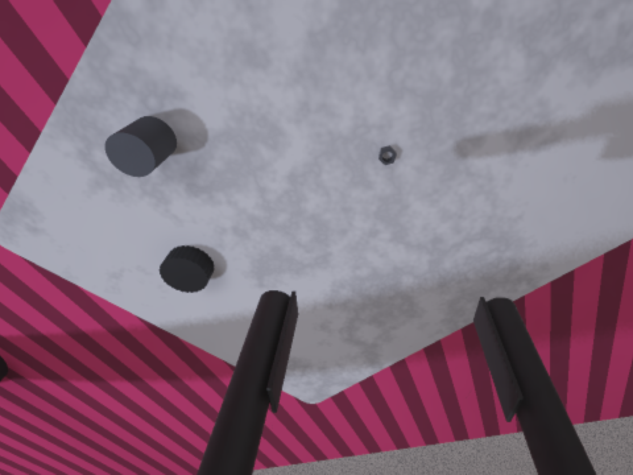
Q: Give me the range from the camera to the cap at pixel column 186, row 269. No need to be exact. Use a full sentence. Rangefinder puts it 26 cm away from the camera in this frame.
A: Measured from the camera, the cap at pixel column 186, row 269 is 26 cm away.
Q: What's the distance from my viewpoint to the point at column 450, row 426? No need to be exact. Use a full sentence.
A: Along the camera's viewing axis, the point at column 450, row 426 is 40 cm out.
